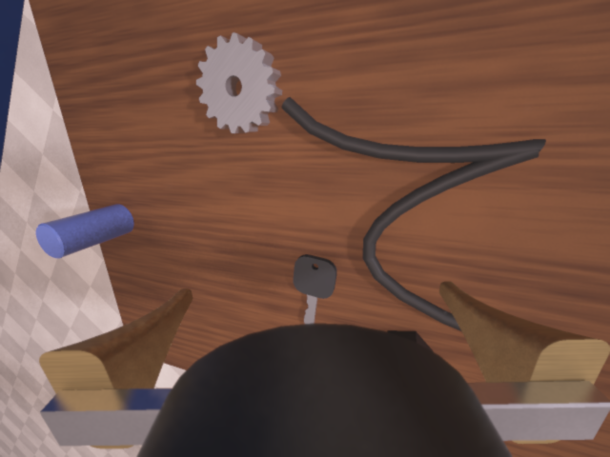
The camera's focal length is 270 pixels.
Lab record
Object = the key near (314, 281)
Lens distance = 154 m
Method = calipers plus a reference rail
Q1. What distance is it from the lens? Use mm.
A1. I think there's been a mix-up: it looks like 154mm, not 154 m.

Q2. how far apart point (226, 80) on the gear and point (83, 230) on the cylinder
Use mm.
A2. 122mm

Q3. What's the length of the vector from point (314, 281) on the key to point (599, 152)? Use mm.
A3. 129mm

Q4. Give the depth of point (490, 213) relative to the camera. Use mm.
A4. 117mm

